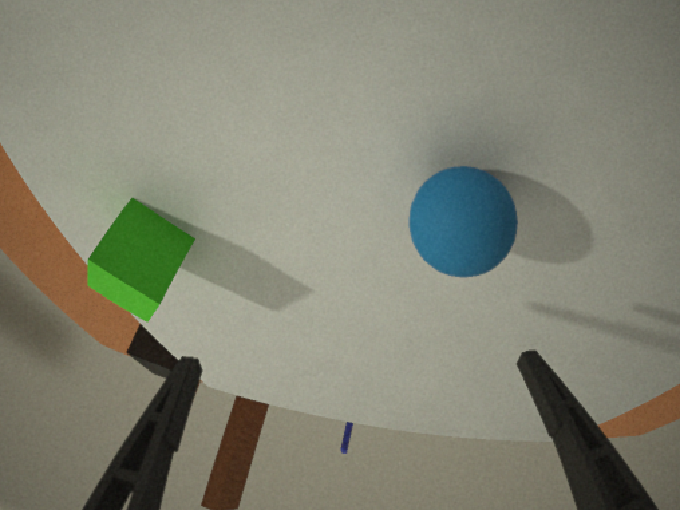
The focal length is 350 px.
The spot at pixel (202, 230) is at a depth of 19 cm.
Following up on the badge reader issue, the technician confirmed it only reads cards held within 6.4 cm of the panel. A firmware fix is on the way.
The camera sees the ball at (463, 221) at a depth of 10 cm.
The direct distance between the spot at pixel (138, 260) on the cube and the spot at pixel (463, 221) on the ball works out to 16.5 cm.
